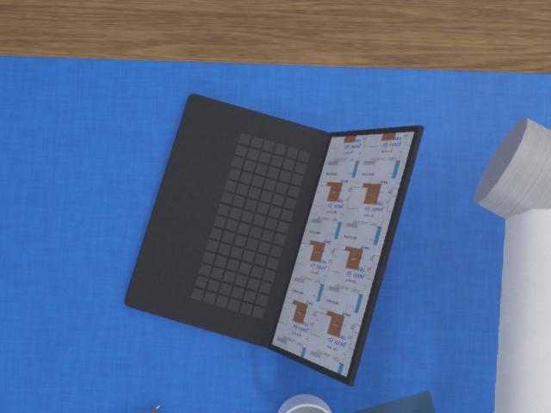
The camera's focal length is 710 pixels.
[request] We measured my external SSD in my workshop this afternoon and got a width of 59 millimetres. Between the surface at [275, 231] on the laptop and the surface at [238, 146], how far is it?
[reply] 143 millimetres
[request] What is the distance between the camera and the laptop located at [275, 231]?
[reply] 1082 millimetres
